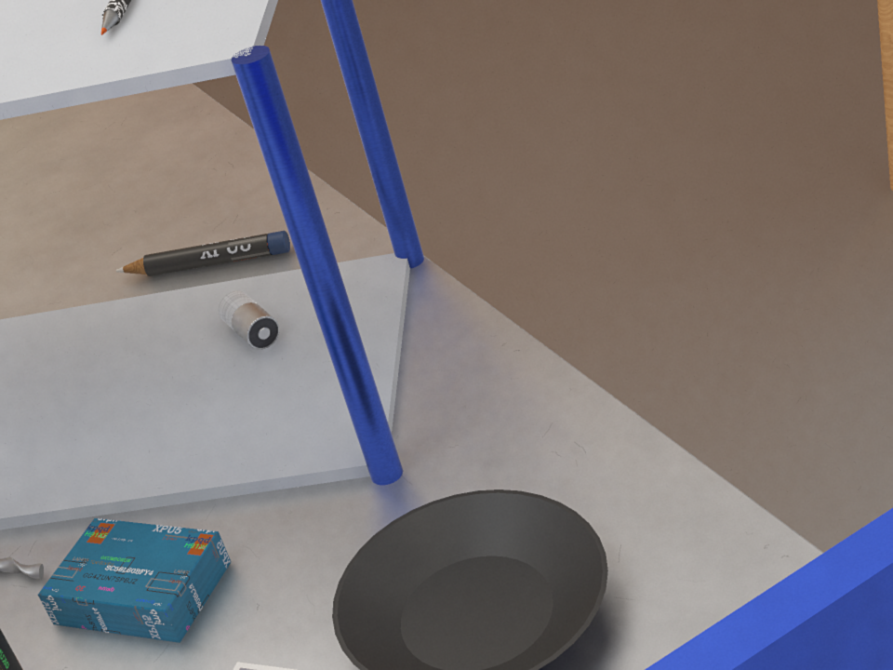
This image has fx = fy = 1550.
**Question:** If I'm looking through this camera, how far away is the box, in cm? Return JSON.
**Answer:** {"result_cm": 92}

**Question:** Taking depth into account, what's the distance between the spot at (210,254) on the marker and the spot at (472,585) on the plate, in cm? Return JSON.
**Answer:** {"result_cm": 45.9}

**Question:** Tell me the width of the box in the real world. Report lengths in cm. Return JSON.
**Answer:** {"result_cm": 9.7}

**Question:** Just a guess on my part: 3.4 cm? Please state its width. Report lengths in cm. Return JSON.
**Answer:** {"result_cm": 9.7}

